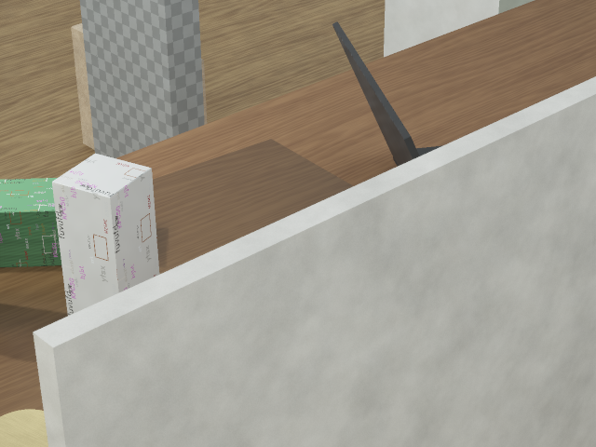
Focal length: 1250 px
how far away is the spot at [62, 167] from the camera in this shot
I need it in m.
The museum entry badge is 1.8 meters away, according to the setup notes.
3.29
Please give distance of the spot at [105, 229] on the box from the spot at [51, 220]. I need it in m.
0.27
